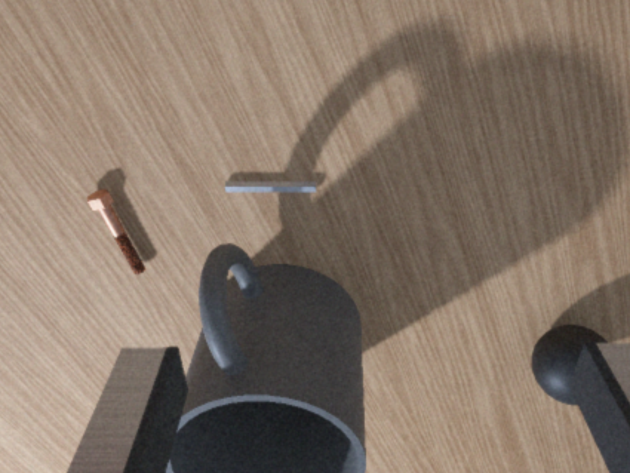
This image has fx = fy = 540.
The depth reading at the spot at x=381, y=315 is 280 mm.
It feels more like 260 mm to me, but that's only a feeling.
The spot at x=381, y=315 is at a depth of 280 mm.
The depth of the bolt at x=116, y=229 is 251 mm.
